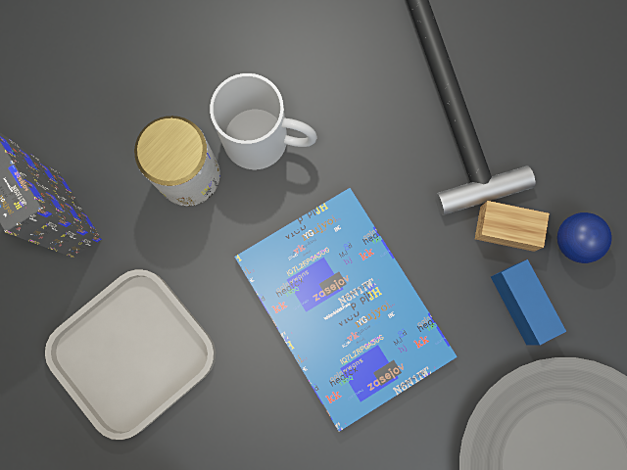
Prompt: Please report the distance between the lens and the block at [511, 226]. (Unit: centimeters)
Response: 76.4

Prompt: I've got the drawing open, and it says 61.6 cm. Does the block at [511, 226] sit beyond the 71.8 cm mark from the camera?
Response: no

